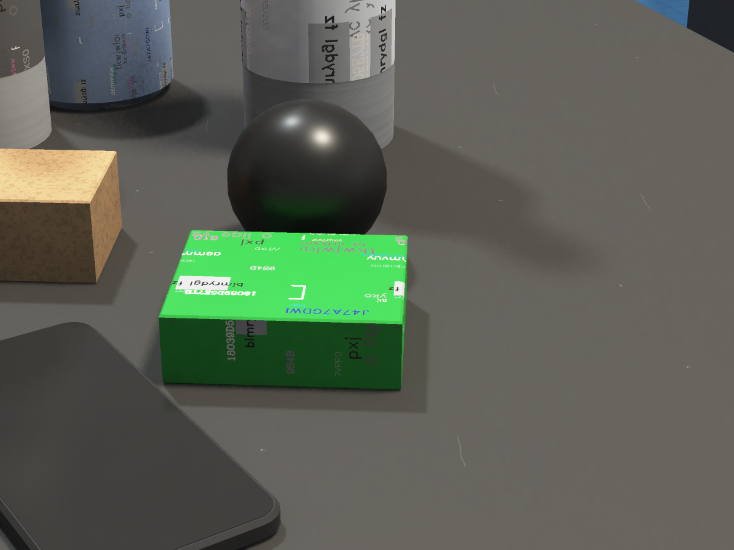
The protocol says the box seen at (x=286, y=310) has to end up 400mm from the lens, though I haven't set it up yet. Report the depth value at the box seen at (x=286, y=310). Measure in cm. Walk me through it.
Real size ~ 8.6 cm
Endpoints: (162, 306), (405, 312)
Size in the image = sqrt((405 - 162)**2 + (312 - 306)**2) = 243 px
Focal length ~ 1510 px
Distance from the camera = focal length * real size / size in the image = 1510 * 8.6 / 243 = 53.4 cm
